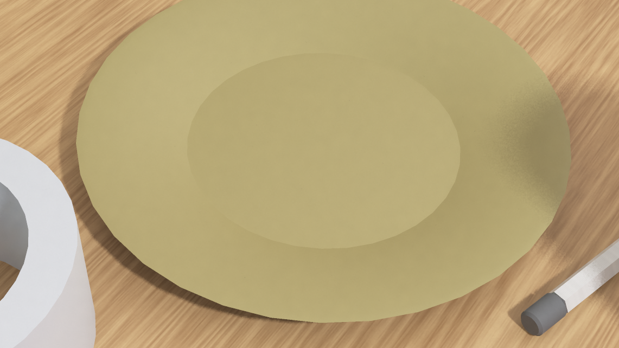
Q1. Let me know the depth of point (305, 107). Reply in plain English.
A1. Maybe 44.7 centimetres.

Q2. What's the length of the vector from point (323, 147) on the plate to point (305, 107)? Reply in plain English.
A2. roughly 2.4 centimetres

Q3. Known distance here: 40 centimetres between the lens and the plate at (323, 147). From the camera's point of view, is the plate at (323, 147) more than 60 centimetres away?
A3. no

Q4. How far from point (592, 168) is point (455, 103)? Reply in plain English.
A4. 5.6 centimetres

